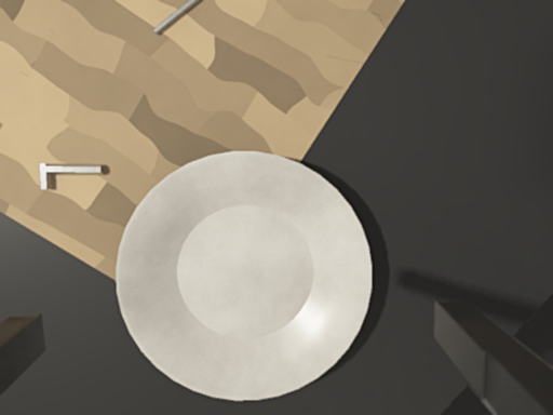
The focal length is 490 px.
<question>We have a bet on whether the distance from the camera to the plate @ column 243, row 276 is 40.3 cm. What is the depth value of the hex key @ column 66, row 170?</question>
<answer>30.5 cm.</answer>
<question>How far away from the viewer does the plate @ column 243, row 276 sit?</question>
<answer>31.9 cm.</answer>
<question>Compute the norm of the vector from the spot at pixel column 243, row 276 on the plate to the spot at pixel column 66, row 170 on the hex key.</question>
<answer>13 cm.</answer>
